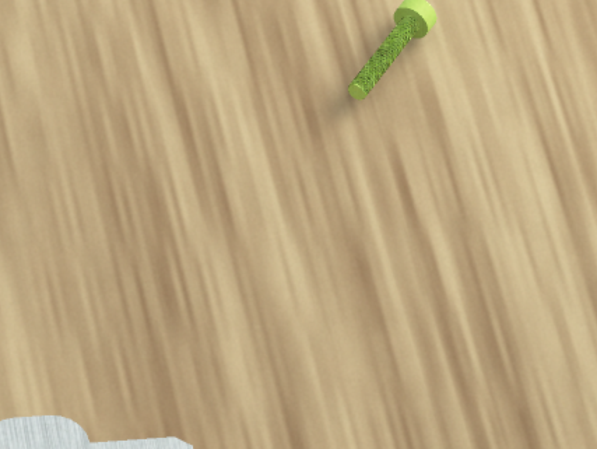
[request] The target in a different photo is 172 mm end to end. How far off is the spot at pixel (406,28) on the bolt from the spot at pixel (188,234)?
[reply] approximately 66 mm
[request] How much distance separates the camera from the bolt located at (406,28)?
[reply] approximately 907 mm
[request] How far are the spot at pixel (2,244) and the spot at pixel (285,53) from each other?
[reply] approximately 75 mm
